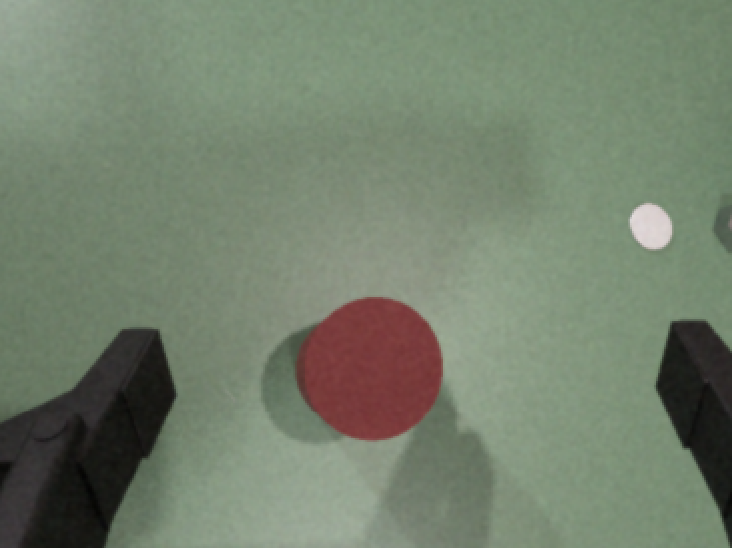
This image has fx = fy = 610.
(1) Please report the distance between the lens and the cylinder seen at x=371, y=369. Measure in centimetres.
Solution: I'd say 17 centimeters.
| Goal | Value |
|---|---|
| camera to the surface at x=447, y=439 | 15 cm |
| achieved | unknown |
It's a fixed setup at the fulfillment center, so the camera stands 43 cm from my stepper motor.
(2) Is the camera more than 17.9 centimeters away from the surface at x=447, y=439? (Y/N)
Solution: Y
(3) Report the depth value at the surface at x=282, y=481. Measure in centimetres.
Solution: 21.6 centimeters or so.
